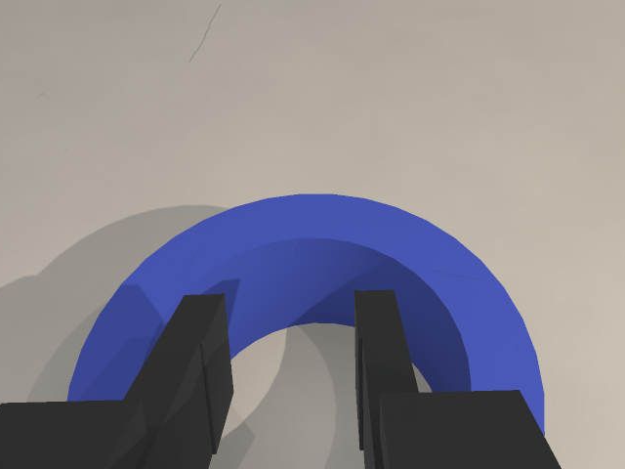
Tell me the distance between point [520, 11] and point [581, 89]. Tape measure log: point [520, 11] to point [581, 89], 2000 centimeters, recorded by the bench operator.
It looks closer to 6.6 centimeters, so I'd double-check that 2000 centimeters.
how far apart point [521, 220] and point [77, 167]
18.3 centimeters.
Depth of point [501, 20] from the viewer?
29.1 centimeters.
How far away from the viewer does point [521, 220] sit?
21.2 centimeters.
